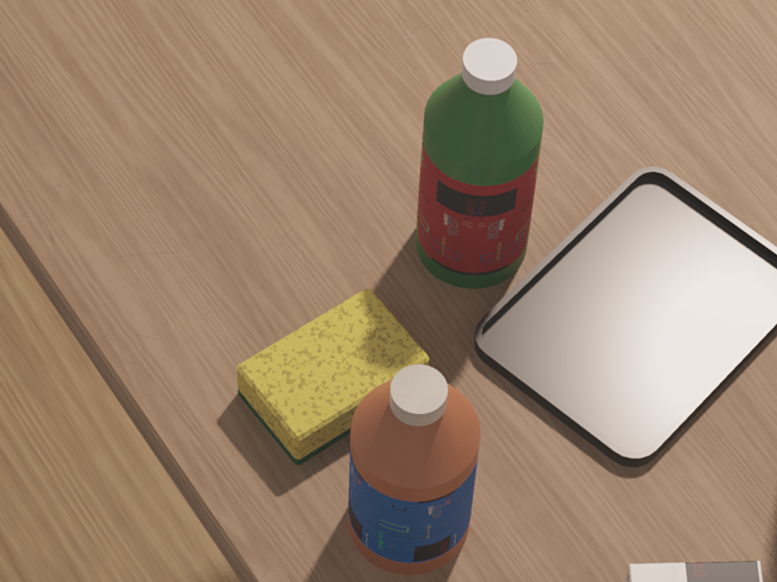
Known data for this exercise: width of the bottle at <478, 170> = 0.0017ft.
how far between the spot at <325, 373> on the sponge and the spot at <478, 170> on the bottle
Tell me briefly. approx 0.5ft
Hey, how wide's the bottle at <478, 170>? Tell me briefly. Roughly 0.2ft. The 0.0017ft figure must have the wrong number or unit.
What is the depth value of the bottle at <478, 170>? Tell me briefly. Somewhere near 4.6ft.
